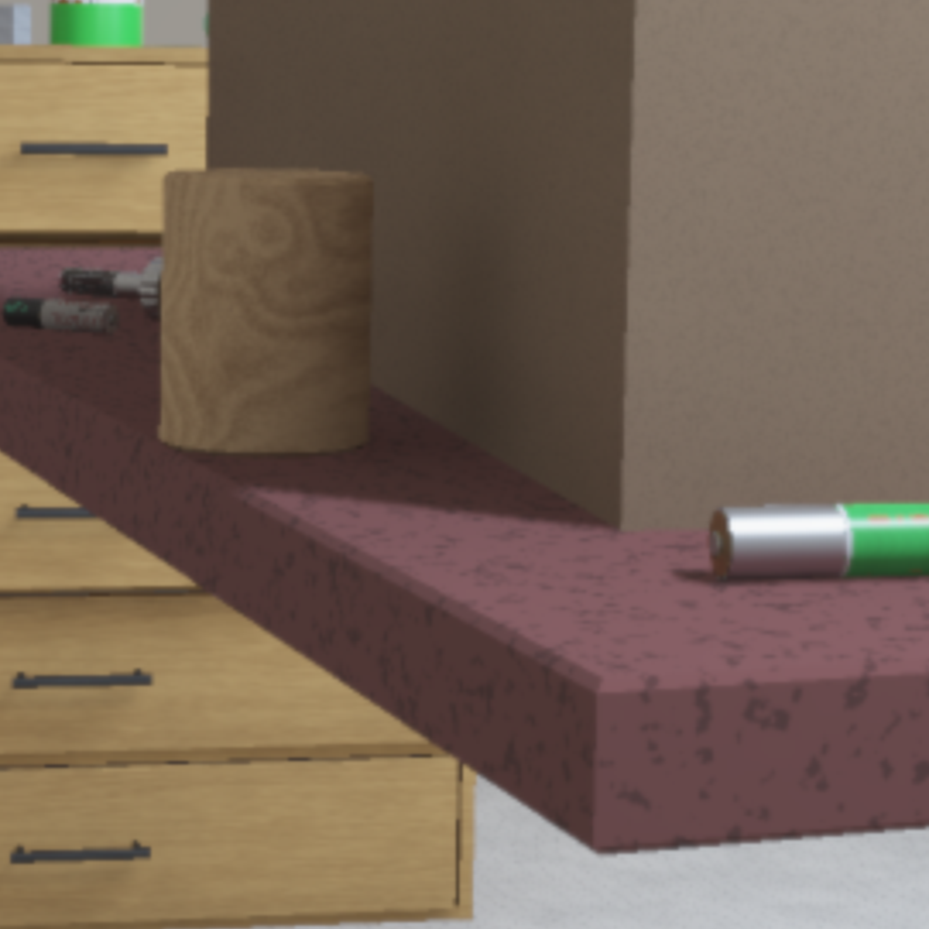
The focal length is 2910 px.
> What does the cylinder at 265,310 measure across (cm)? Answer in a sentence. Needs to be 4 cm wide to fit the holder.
My estimate is 5.1 cm.
